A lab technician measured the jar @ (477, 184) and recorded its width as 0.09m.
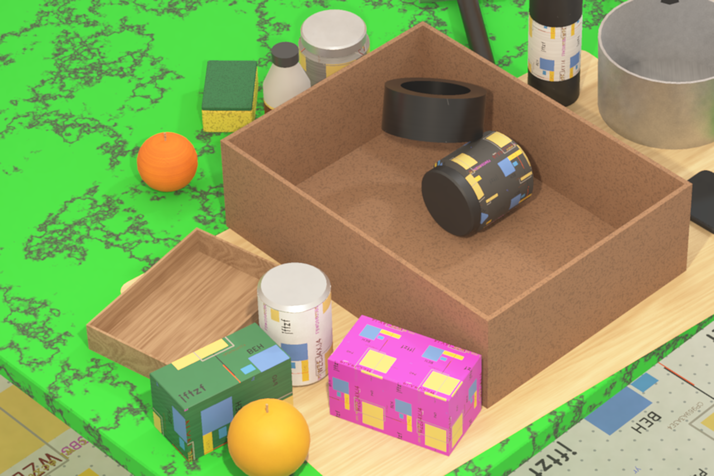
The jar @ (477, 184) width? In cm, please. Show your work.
Actual size = 9.0 cm (from the question)
So the width is 9.0 cm.
